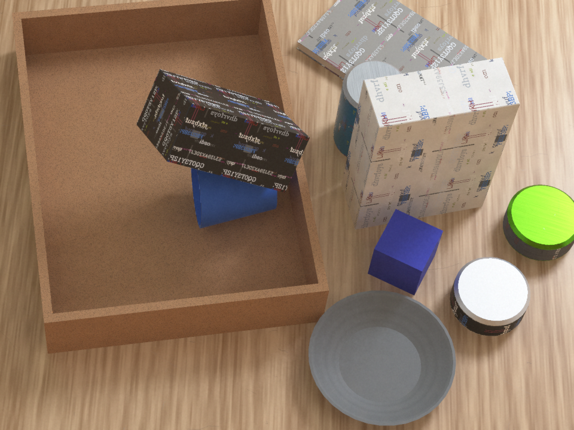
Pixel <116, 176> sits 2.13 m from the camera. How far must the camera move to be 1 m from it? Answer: 1.13 m
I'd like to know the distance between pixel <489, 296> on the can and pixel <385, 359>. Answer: 0.16 m
